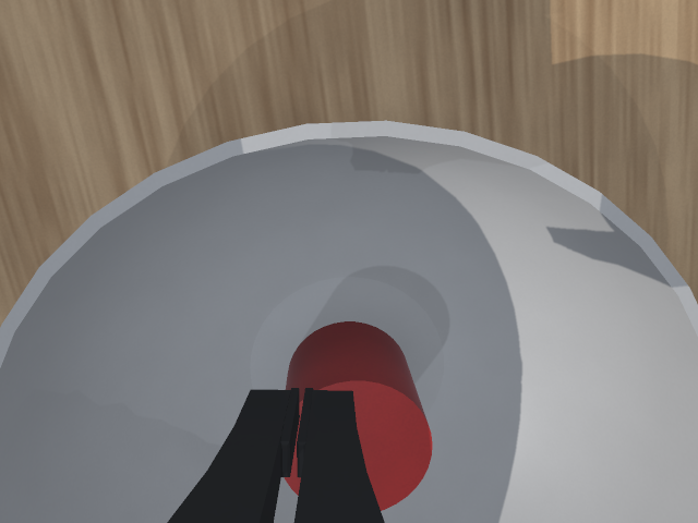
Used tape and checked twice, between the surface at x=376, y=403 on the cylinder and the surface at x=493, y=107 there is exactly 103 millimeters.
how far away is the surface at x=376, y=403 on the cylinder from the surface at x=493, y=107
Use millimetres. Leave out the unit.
103
